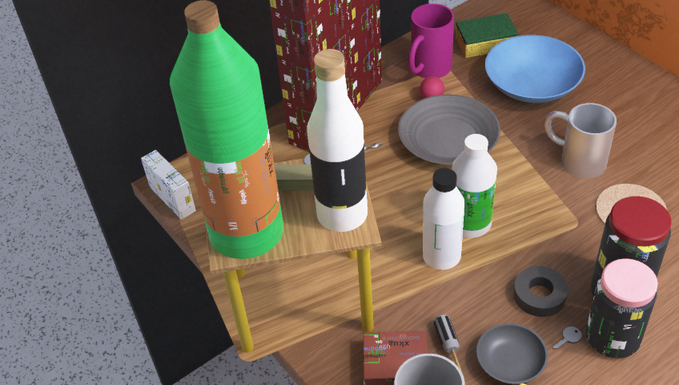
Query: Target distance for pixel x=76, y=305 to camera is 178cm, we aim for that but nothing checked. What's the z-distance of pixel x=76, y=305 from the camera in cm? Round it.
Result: 239
